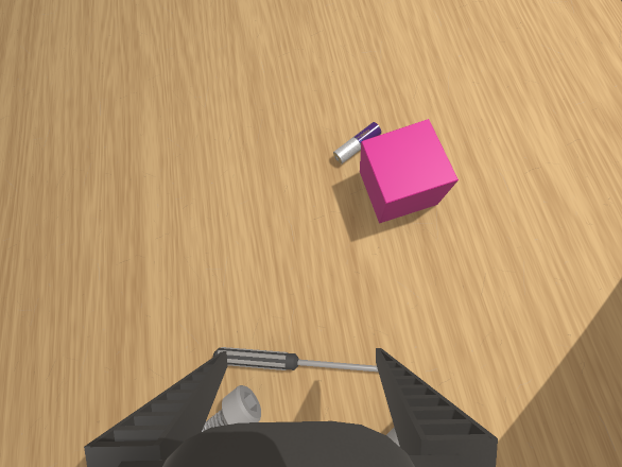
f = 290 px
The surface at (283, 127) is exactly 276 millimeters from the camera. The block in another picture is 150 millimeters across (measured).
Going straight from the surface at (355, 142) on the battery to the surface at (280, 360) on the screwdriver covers 185 millimeters.
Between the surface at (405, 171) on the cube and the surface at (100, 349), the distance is 286 millimeters.
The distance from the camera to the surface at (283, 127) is 276 millimeters.
